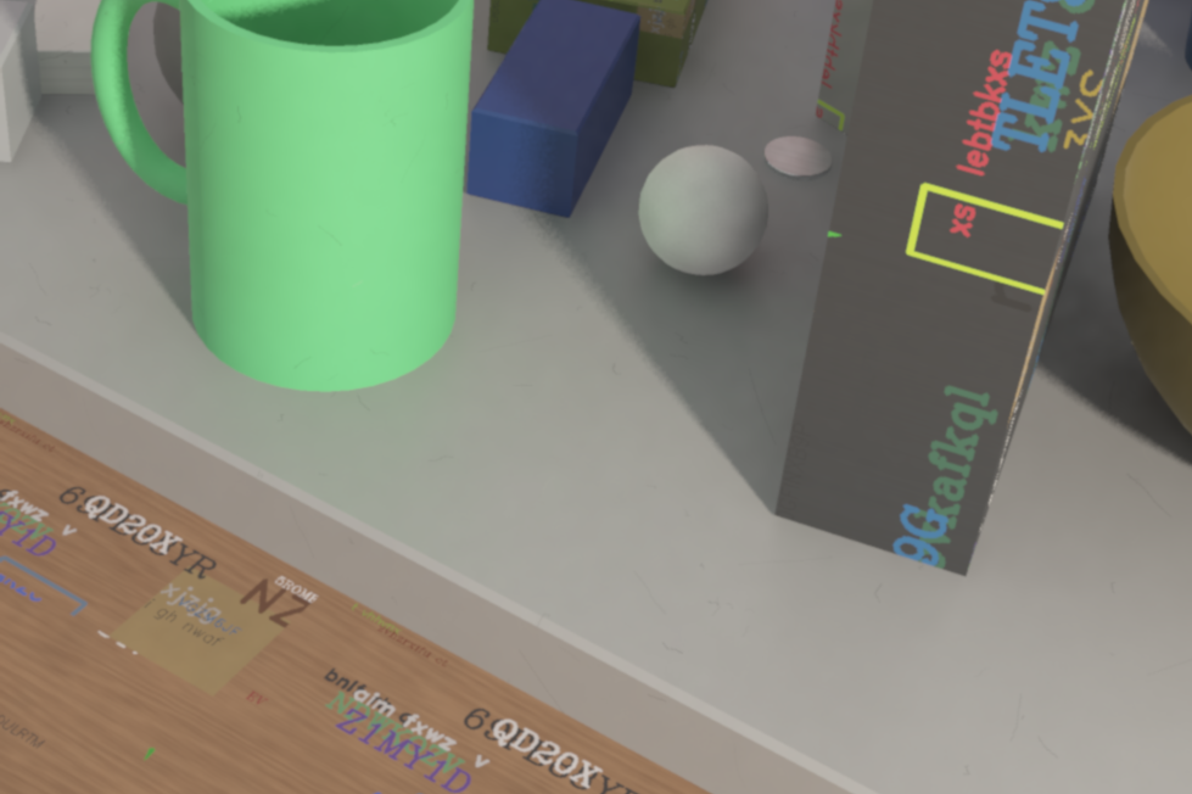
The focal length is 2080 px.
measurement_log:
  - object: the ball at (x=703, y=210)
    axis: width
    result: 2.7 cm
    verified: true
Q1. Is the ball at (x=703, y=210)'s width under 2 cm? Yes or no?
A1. No.

